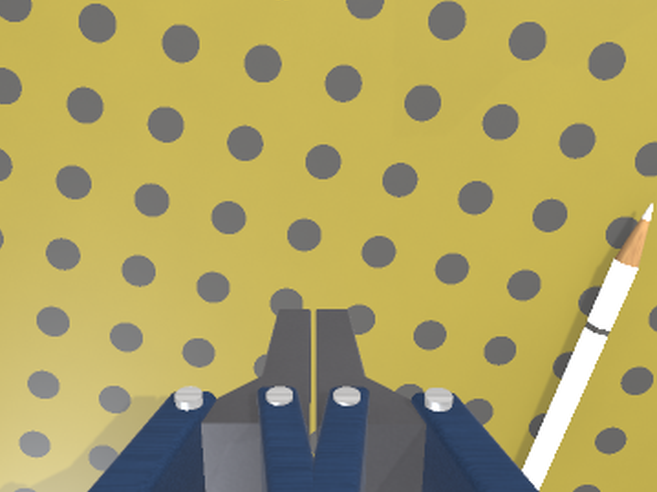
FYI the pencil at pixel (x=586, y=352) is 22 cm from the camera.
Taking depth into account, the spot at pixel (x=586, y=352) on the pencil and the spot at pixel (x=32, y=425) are 18 cm apart.
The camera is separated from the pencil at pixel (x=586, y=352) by 22 cm.
